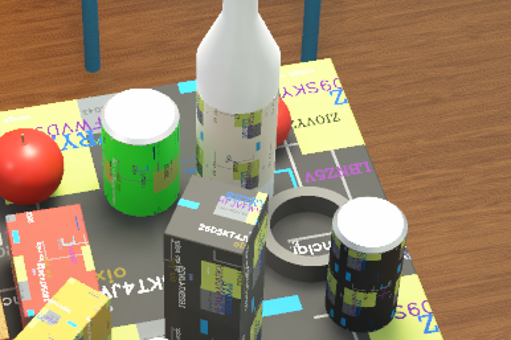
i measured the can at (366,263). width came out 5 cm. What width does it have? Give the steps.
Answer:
Physical span ≈ 5.0 cm (given)
Answer: 5.0 cm
